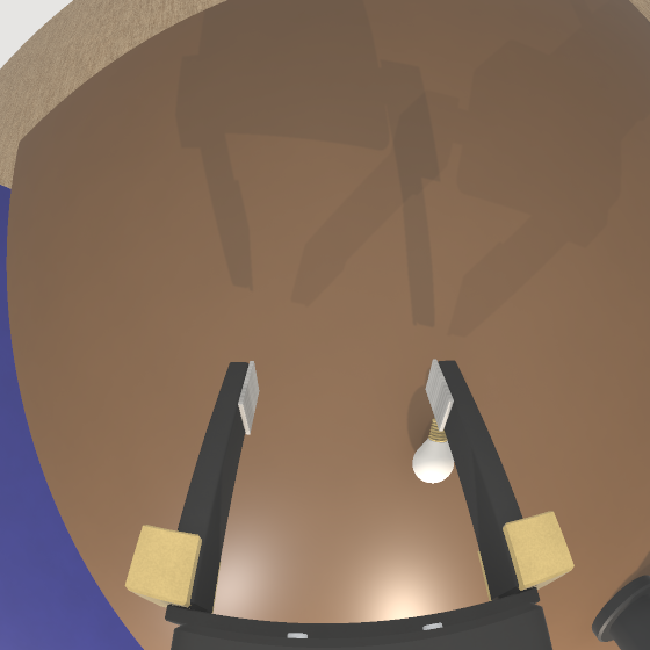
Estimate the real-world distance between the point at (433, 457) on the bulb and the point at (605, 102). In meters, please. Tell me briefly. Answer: ~0.36 meters
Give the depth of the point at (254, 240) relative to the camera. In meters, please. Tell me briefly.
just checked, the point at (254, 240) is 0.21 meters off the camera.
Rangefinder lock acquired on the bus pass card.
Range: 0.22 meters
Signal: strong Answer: It's 0.21 meters away.
